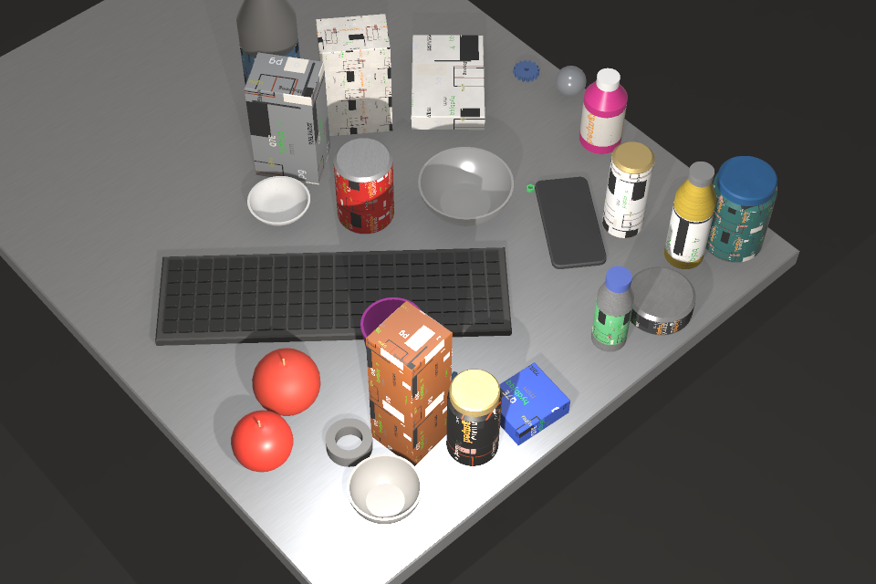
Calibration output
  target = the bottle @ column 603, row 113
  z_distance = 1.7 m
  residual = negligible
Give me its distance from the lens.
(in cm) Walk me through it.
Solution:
Depth ≈ 170.0 cm (given)
So the depth is 170.0 cm.
